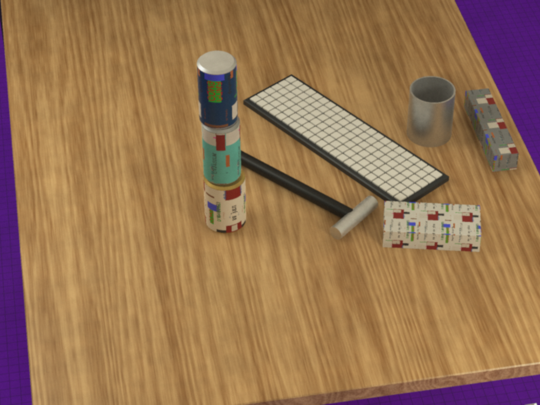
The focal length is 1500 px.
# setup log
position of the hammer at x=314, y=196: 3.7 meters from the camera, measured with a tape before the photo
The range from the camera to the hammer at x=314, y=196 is 3.7 meters.
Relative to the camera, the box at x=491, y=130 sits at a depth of 3.9 meters.
